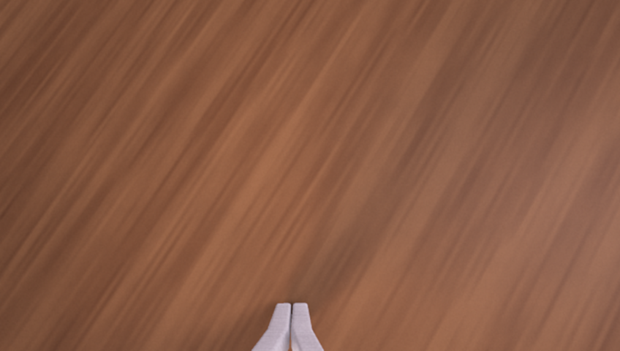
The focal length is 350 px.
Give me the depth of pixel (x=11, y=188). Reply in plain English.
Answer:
Depth: 7 inches.
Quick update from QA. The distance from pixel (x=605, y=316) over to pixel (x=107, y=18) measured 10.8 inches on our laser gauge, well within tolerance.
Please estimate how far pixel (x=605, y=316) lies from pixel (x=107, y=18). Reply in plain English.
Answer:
You said it's 10.8 inches.
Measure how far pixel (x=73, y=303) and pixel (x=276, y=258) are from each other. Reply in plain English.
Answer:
3.8 inches
